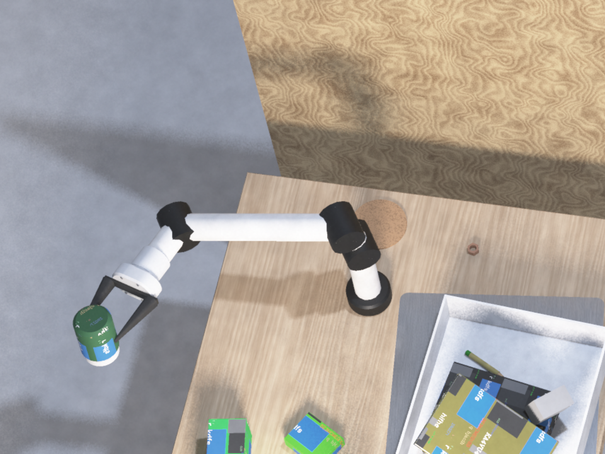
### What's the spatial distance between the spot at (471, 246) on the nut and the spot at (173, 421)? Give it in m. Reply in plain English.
Straight-line distance, the spot at (471, 246) on the nut to the spot at (173, 421): 1 m.

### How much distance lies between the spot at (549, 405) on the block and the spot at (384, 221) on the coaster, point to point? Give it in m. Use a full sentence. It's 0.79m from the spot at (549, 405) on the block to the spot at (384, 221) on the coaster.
Taking depth into account, the spot at (549, 405) on the block and the spot at (384, 221) on the coaster are 0.79 m apart.

